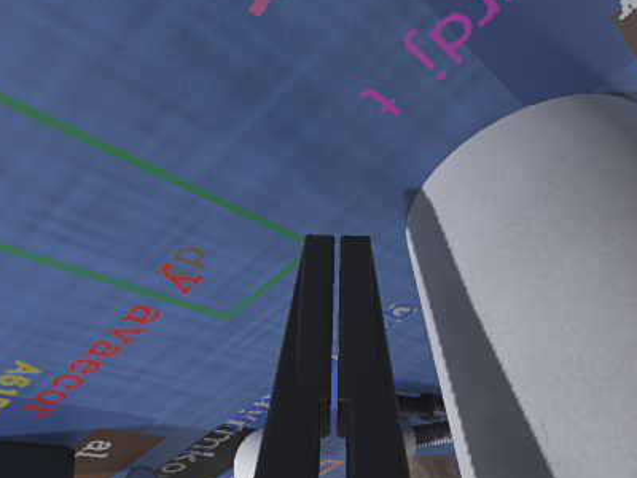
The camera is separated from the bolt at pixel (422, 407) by 207 millimeters.
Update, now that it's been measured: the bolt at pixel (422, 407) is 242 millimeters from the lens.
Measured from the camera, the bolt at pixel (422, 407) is 242 millimeters away.
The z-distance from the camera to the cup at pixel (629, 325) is 96 millimeters.
